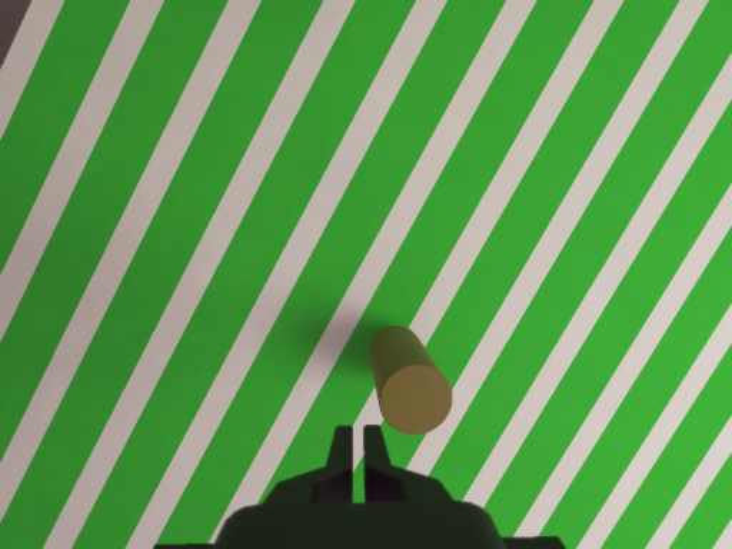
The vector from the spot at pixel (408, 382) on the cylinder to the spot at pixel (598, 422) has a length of 16 cm.
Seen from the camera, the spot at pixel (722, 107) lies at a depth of 23 cm.
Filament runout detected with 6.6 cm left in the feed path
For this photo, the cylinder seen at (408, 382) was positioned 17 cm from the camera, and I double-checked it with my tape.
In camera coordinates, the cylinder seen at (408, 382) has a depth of 17 cm.
